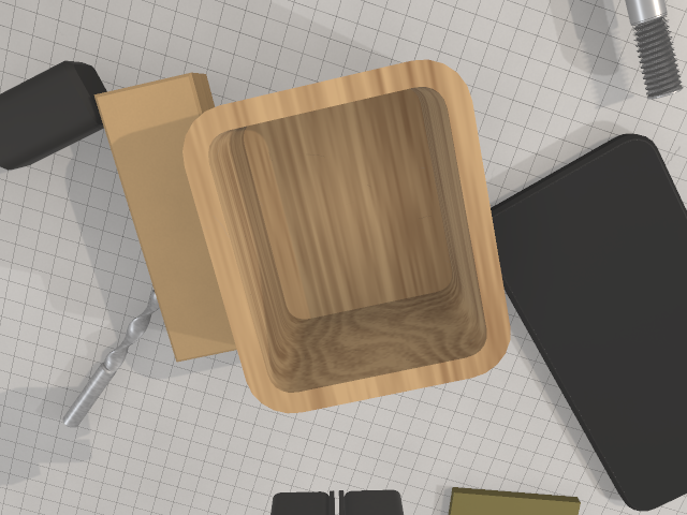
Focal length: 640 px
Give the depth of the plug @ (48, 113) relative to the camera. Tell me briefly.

Estimated at 21.9 cm.

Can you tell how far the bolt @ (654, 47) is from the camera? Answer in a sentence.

The bolt @ (654, 47) sits about 21.8 cm away.

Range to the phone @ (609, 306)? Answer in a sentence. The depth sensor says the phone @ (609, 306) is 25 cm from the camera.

That's 25 cm.

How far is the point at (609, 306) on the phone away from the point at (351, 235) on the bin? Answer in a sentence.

I get 10.4 cm.

